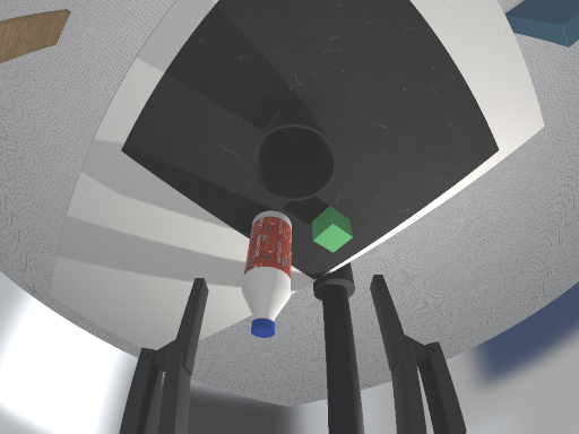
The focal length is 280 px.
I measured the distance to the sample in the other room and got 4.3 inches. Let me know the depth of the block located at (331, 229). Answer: 16.6 inches
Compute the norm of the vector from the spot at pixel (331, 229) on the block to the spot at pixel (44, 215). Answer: 99.1 inches
